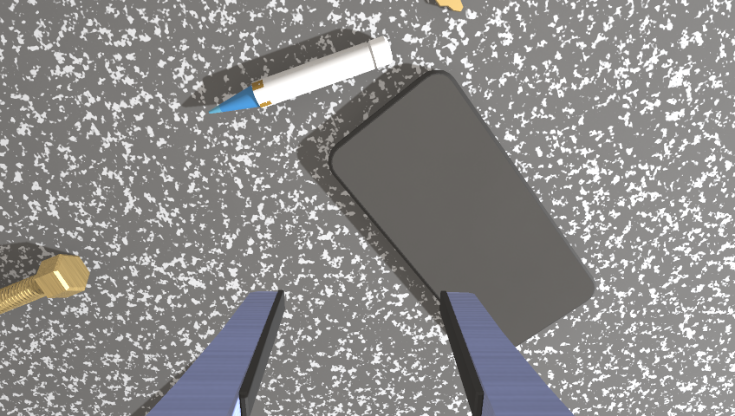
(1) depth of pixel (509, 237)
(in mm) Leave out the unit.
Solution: 212
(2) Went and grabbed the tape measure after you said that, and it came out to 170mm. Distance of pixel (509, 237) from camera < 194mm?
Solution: Yes
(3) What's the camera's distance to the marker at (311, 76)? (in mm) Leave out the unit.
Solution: 148
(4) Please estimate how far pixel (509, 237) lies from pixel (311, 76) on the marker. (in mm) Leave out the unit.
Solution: 98
